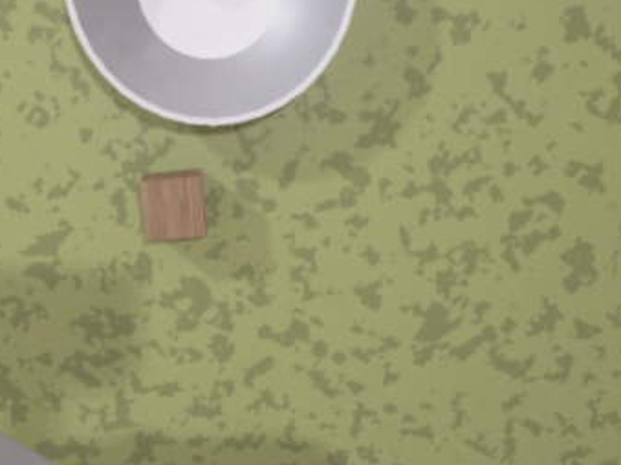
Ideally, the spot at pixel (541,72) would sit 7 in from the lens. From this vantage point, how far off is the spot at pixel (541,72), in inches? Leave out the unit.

15

